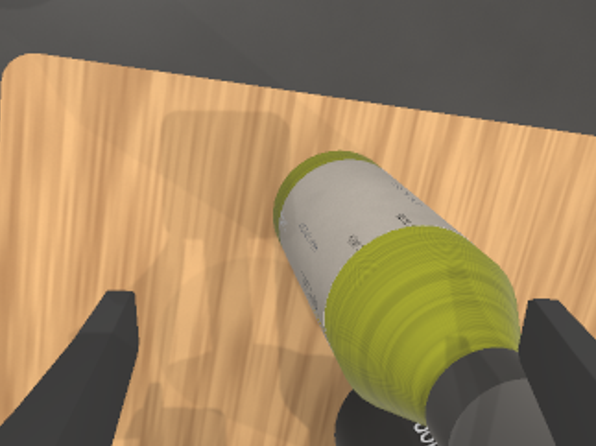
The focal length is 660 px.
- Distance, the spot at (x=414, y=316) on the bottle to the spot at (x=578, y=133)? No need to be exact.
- 18 centimeters
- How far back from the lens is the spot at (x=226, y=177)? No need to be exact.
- 27 centimeters
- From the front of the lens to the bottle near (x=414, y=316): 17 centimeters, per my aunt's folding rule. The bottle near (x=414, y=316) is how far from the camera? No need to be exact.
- 17 centimeters
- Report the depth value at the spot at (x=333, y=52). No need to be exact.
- 27 centimeters
